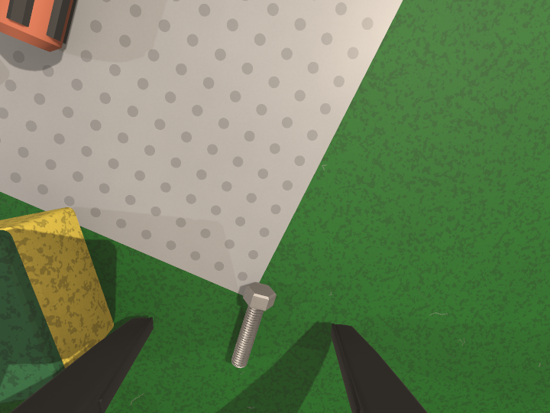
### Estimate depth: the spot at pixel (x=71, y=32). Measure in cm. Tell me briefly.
Roughly 12.2 cm.

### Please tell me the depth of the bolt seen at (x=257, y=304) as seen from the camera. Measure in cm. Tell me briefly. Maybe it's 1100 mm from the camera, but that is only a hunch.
Around 13.5 cm.

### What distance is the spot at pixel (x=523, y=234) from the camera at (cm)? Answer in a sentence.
It's 14.4 cm away.

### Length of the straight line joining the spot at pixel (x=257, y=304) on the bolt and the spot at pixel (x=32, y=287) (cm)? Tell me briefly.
Just about 8.3 cm.

